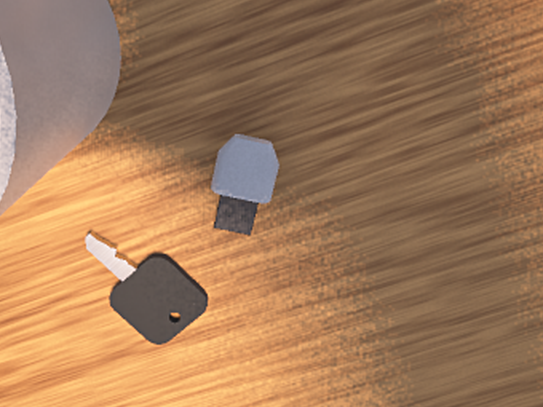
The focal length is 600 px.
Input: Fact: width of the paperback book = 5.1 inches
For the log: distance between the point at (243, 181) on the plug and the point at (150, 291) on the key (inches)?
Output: 2 inches or so.
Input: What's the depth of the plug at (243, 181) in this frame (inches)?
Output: The plug at (243, 181) sits about 7.1 inches away.
